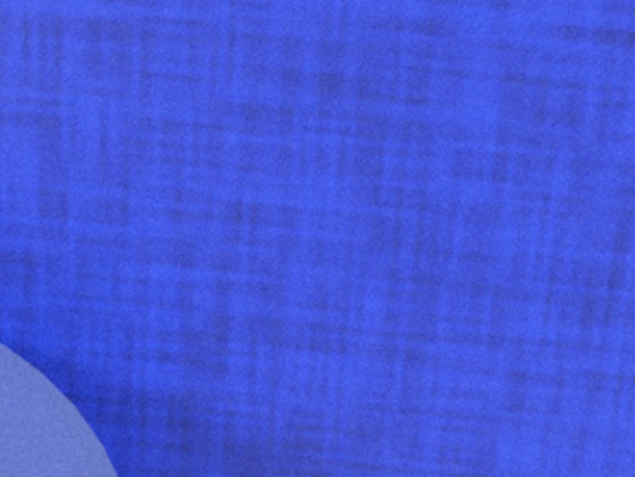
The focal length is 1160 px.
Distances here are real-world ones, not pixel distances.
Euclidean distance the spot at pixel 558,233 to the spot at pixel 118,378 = 89 mm
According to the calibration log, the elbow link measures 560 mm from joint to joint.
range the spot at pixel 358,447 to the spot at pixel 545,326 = 44 mm
